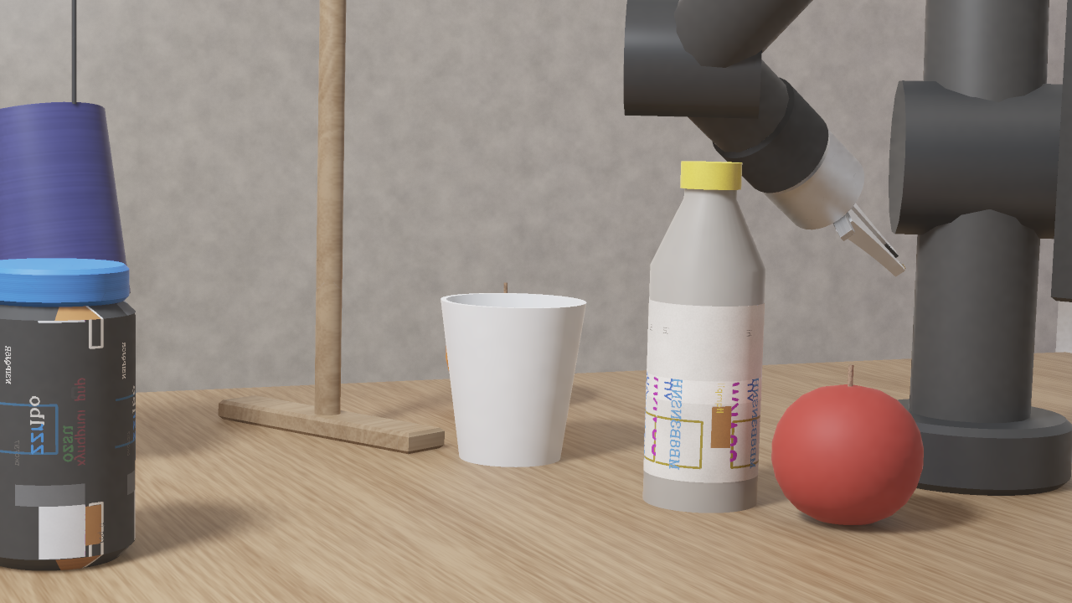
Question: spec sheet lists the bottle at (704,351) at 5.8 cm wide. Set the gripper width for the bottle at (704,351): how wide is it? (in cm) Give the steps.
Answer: Real size ≈ 5.8 cm (your figure)
No estimate is needed, so the answer is 5.8 cm.
